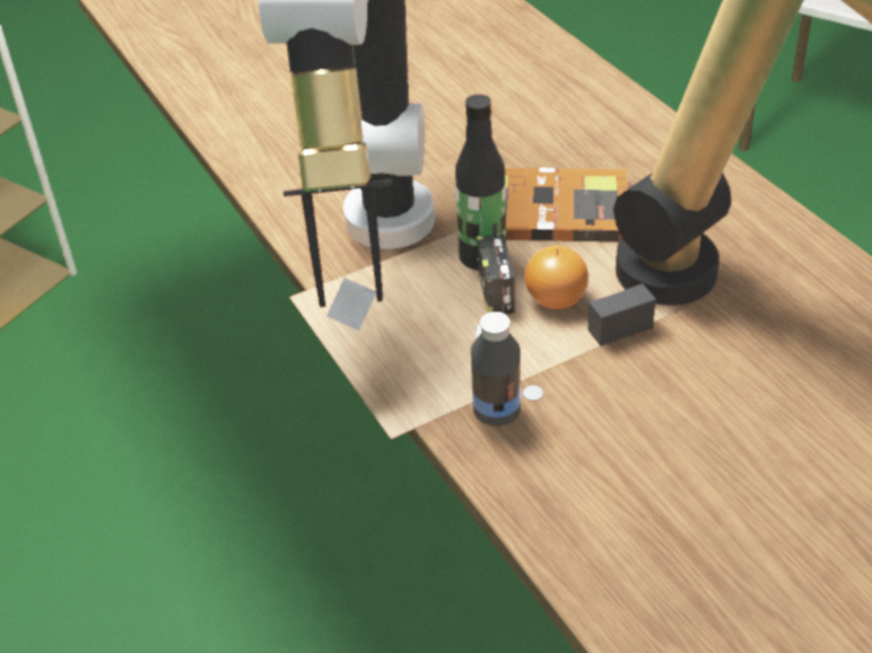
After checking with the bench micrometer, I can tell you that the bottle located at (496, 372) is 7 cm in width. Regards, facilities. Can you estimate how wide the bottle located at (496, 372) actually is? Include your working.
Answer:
True size ≈ 7.0 cm (from the question)
So the width is 7.0 cm.
